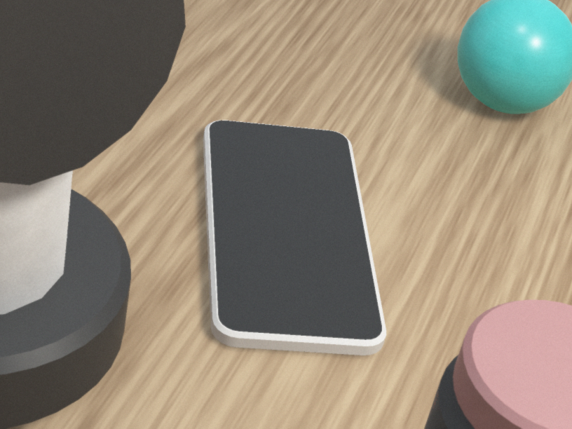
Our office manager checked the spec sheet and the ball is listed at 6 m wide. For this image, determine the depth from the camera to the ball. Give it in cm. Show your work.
6 m can't be right, so I'll go by the picture.
Actual span ≈ 5.9 cm
Edges: (474, 96), (560, 10)
Span in the image = sqrt((560 - 474)^2 + (96 - 10)^2) = 122 px
Focal length ≈ 1330 px
Depth = focal length * actual span / span in the image = 1330 * 5.9 / 122 = 64.3 cm
